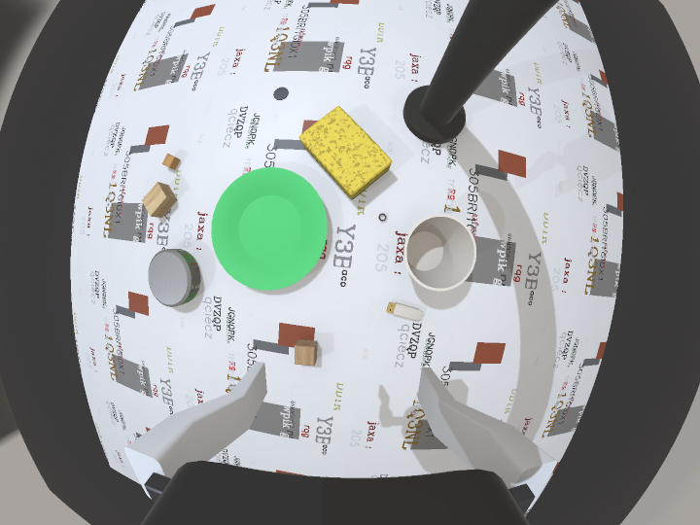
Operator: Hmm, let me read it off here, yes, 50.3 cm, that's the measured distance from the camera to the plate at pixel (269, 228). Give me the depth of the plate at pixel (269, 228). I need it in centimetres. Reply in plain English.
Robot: 50.3 cm.
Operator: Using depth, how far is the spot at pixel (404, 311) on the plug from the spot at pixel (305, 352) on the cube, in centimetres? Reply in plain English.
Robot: It comes to 19.3 cm.
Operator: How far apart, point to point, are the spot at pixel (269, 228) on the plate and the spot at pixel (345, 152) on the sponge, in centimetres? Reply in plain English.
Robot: Straight line: 19.4 cm.
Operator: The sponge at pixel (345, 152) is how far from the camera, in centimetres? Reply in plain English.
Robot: The depth is 44.5 cm.
